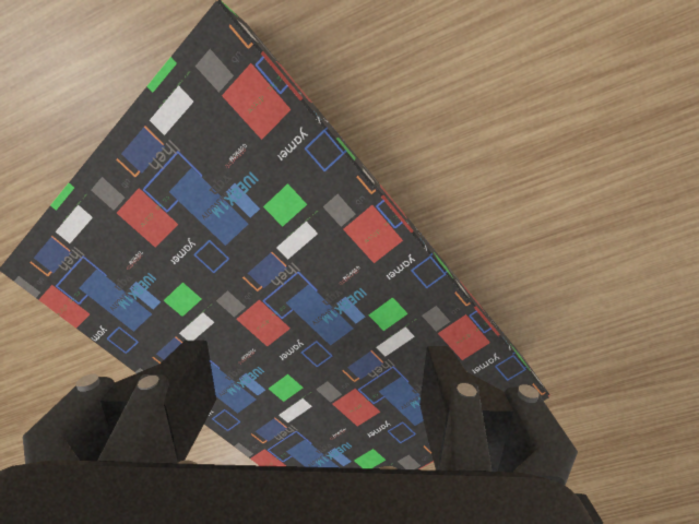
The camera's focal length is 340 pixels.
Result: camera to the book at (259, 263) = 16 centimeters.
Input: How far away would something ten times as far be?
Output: It works out to 160 centimeters.
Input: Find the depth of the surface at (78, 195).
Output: The range from the camera to the surface at (78, 195) is 15 centimeters.
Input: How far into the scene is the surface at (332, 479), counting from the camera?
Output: The depth at the surface at (332, 479) is 6 centimeters.
